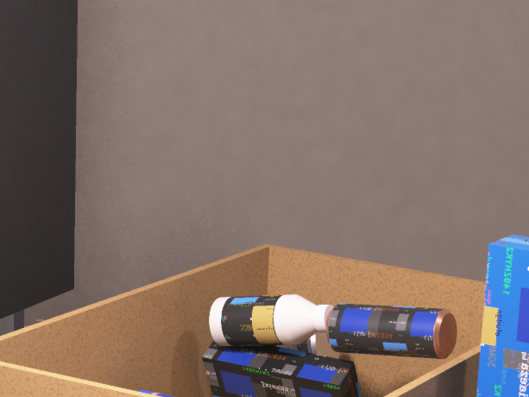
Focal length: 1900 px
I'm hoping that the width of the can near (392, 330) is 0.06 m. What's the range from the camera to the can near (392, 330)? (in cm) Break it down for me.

True size ≈ 5.1 cm
Endpoints: (390, 355), (392, 307)
Size in the image = √((392 - 390)² + (355 - 307)²) = 48 px
Distance from the camera = focal length · true size / size in the image = 1900 · 5.1 / 48 = 201.9 cm
